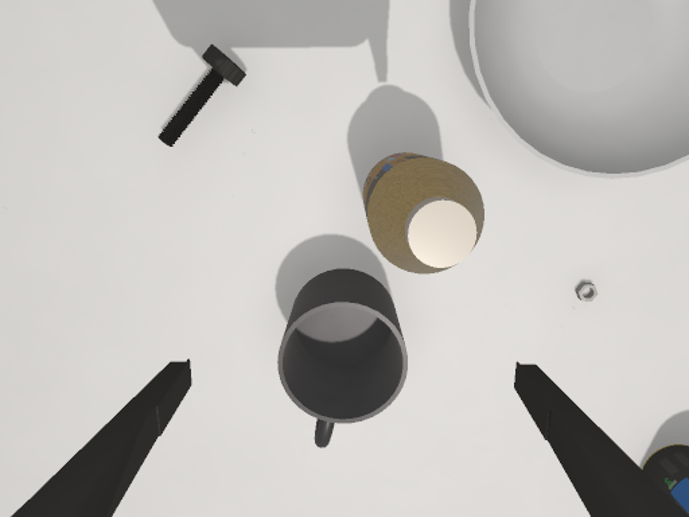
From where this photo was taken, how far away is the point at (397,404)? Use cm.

Approximately 42.2 centimeters

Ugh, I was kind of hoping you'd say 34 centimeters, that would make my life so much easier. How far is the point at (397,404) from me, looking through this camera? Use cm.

Approximately 42.2 centimeters

